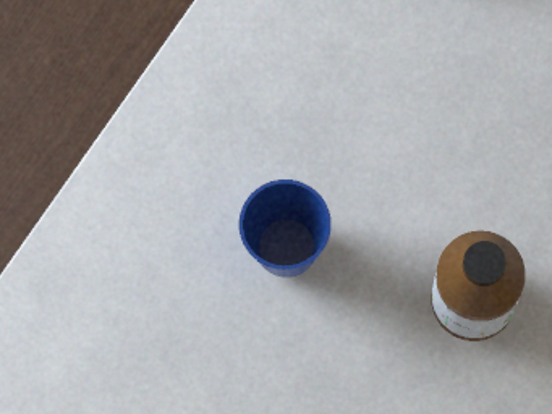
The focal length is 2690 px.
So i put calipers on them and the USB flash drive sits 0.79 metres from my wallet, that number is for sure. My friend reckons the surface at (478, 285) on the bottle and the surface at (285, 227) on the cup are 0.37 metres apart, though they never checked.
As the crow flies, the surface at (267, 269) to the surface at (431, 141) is 0.17 metres.
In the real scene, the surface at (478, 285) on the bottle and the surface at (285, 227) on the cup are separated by 0.2 metres, point to point.
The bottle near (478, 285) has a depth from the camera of 1.89 metres.
